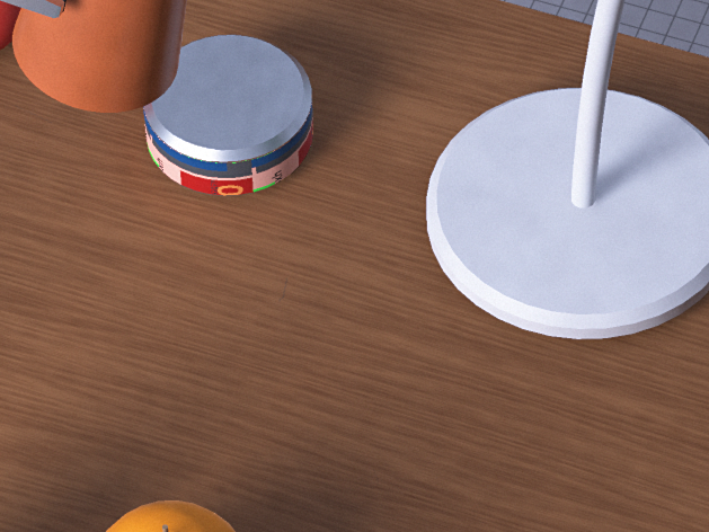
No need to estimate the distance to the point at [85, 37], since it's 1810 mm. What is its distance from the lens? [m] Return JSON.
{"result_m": 1.81}
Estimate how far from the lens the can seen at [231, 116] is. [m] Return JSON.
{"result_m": 2.17}
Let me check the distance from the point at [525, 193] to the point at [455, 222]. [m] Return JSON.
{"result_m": 0.05}
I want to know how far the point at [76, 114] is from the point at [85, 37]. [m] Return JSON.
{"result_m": 0.42}
